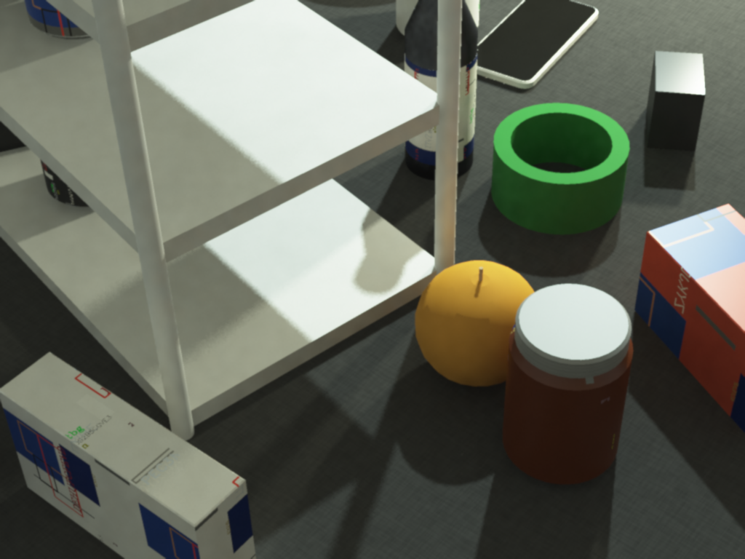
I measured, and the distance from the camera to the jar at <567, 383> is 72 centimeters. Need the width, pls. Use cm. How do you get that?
Depth ~ 72.0 cm (from the question)
Endpoints: (506, 374), (626, 393)
Size in pixels = sqrt((626 - 506)**2 + (393 - 374)**2) = 121 px
Focal length ~ 1330 px
Actual size = depth * size in pixels / focal length = 72.0 * 121 / 1330 = 6.6 cm
